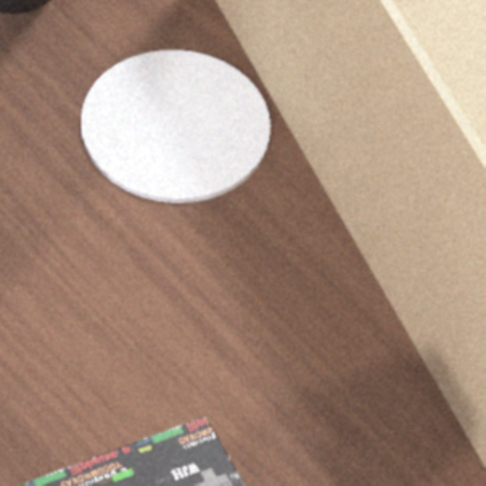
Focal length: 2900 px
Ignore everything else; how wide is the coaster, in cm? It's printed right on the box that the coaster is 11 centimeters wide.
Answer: 11 centimeters
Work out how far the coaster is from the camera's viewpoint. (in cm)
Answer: 171 centimeters
